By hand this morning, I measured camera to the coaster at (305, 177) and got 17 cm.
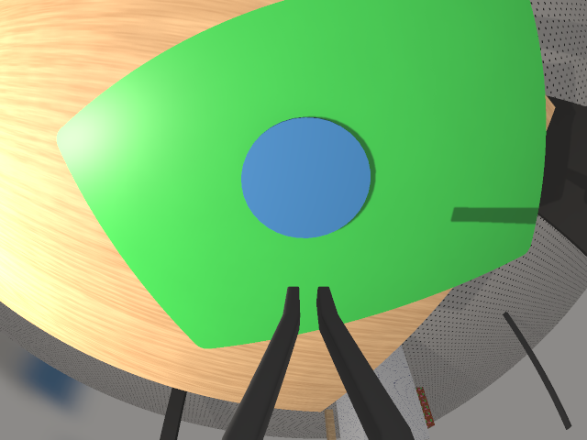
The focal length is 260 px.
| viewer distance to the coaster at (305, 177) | 17 cm |
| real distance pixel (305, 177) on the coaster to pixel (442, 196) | 11 cm |
